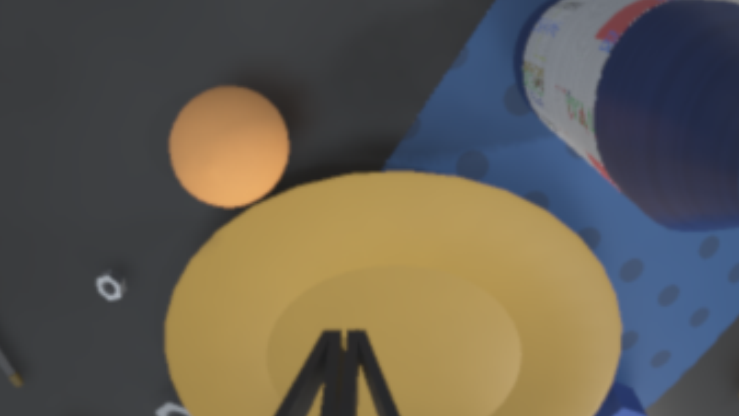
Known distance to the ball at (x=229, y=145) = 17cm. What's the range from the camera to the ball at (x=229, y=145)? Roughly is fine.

17cm

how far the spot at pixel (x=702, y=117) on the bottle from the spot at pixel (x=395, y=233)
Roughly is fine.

Approx. 15cm

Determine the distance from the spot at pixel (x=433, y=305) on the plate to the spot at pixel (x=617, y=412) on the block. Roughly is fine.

Approx. 14cm

